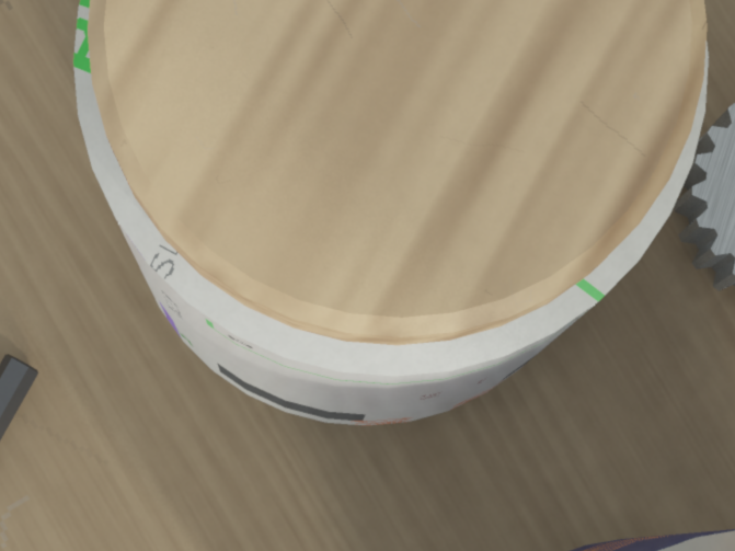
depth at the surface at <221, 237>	28.9 centimeters
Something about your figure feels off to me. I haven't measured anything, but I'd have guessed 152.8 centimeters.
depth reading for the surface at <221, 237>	28.9 centimeters
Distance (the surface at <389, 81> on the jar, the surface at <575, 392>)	14.1 centimeters
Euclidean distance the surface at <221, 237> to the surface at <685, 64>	5.5 centimeters
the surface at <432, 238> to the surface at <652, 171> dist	2.6 centimeters
